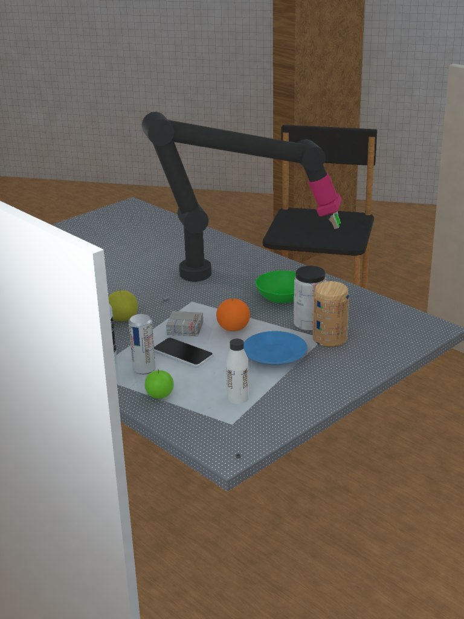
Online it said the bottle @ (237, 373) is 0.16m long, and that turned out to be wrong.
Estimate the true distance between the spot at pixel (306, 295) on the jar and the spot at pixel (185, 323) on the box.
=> ~0.31m
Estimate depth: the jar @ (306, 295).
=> ~2.2m
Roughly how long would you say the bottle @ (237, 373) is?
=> ~0.15m
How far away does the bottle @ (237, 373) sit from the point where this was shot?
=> ~1.94m
